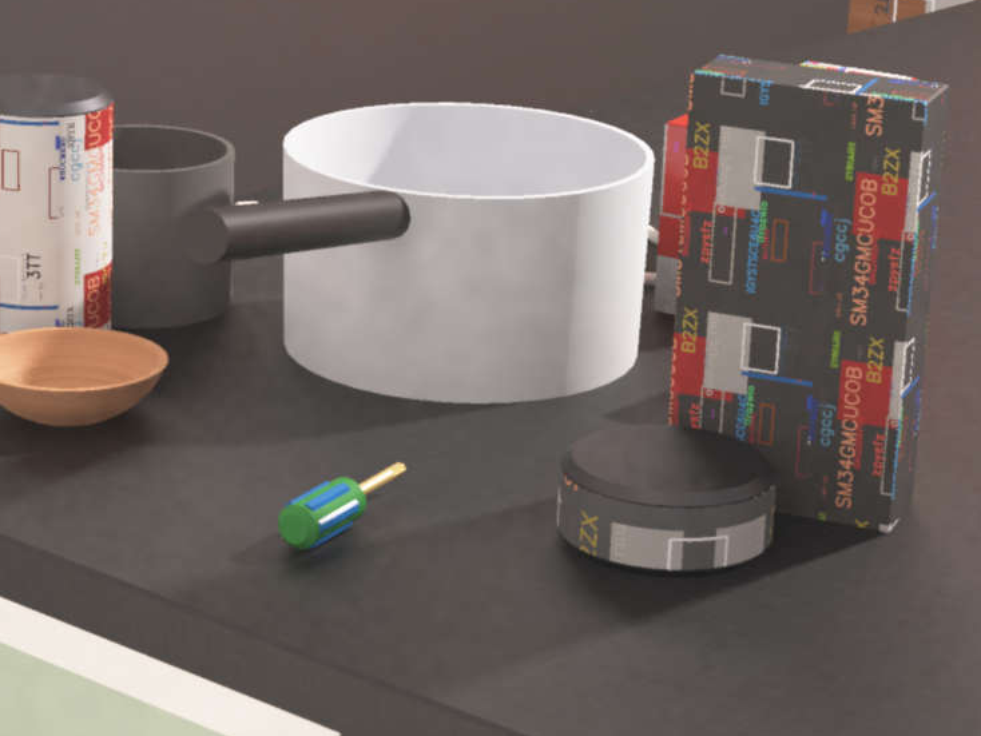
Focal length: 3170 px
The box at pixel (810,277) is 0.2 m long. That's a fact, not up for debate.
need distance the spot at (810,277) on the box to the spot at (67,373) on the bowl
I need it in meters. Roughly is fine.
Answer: As the crow flies, the spot at (810,277) on the box to the spot at (67,373) on the bowl is 0.4 m.
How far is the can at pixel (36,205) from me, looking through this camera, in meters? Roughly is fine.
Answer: Measured from the camera, the can at pixel (36,205) is 1.5 m away.
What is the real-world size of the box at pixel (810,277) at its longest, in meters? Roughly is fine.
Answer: Along its longest axis, the box at pixel (810,277) measures 0.2 m.
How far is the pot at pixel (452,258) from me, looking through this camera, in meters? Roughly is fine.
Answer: The distance between the lens and the pot at pixel (452,258) is 1.5 m.
